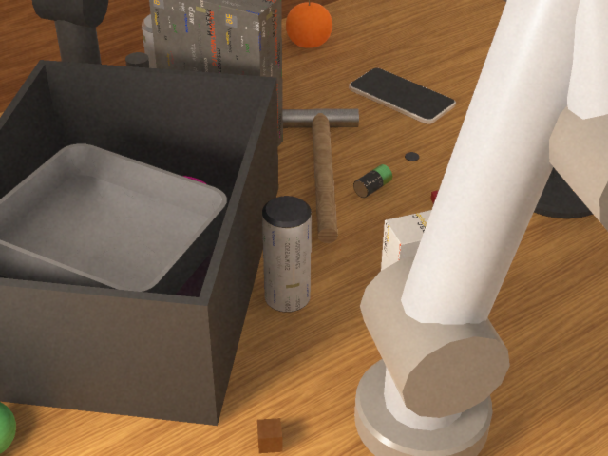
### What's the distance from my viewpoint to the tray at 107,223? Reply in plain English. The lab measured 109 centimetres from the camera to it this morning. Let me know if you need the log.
The answer is 109 centimetres.

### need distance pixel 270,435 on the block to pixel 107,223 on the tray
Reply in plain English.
31.4 centimetres

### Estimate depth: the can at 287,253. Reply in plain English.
106.4 centimetres.

